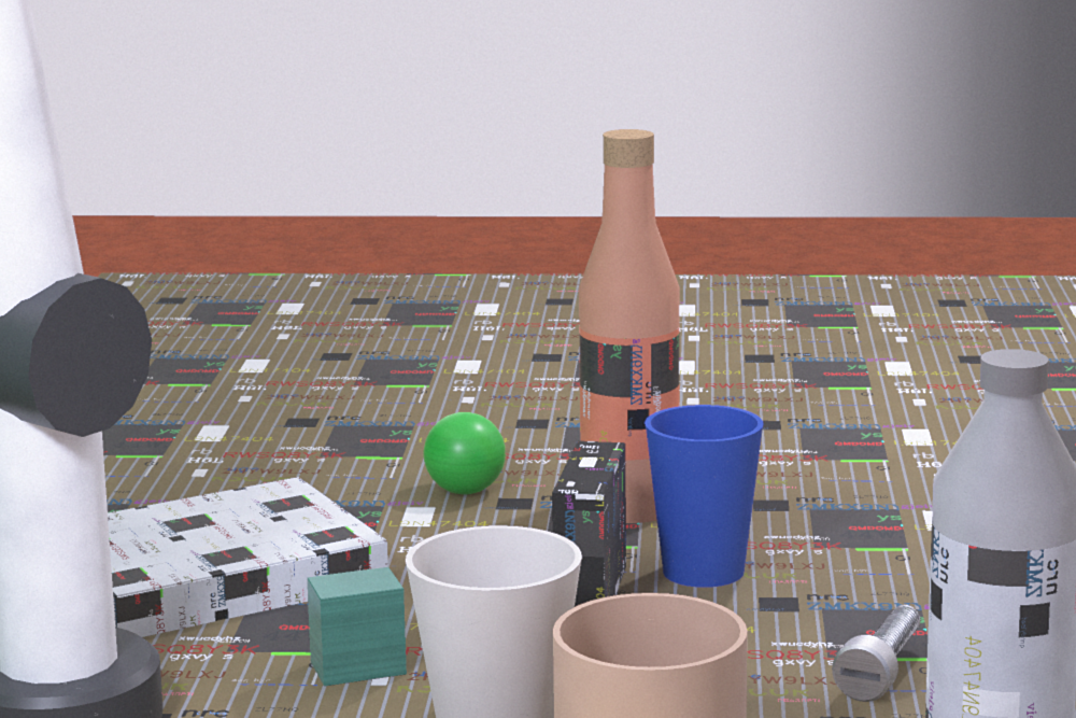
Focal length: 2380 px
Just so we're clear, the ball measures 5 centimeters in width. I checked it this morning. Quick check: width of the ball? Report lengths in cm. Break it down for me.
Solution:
Physical span = 5.0 cm (given)
There's nothing to calculate: the width is 5.0 cm.
